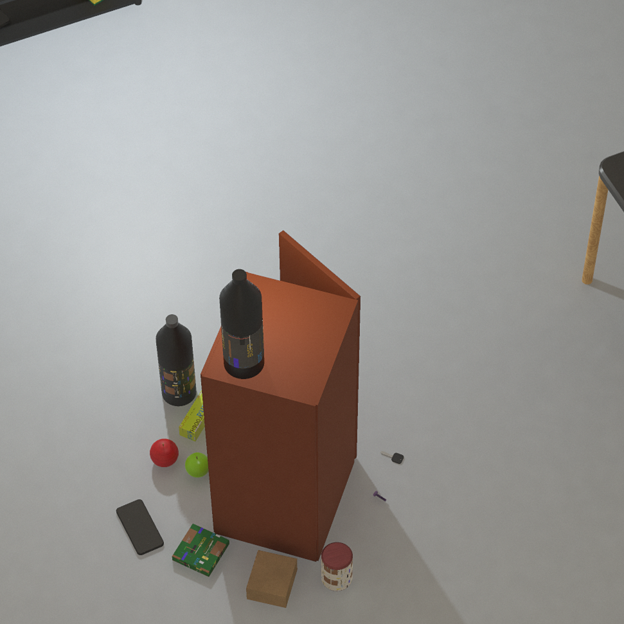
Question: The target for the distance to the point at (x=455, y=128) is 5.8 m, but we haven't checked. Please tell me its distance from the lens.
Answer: Around 5.73 m

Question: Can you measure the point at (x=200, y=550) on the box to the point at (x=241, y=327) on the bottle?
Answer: Around 0.85 m

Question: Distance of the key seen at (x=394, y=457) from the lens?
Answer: Around 5.09 m

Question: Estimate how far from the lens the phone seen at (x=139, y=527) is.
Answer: Around 4.96 m

